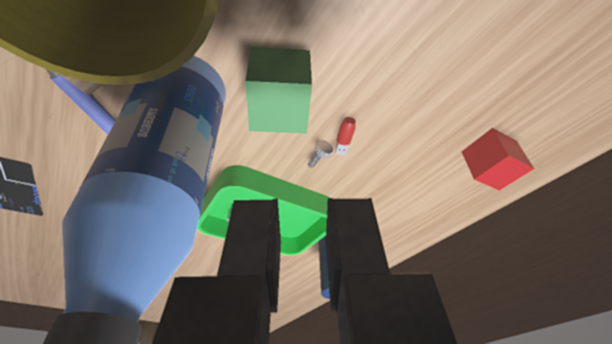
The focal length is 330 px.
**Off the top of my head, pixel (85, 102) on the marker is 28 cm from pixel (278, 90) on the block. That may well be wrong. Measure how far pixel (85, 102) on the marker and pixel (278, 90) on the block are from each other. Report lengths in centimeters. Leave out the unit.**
13.5

